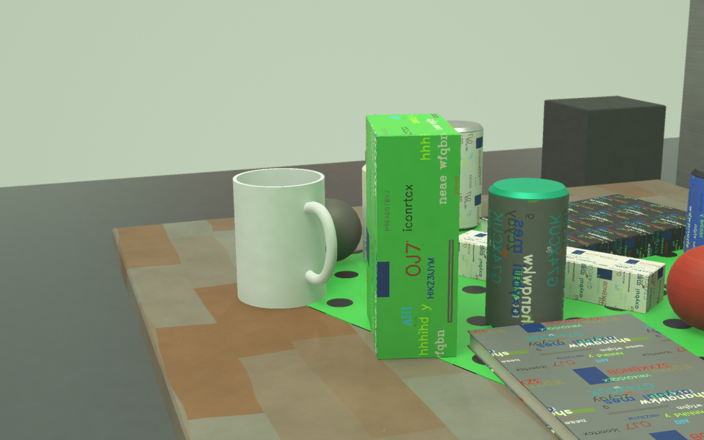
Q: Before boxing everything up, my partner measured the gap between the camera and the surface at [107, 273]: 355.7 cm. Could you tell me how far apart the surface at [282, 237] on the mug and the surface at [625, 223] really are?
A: 40.8 cm
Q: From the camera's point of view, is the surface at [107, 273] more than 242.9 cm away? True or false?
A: true
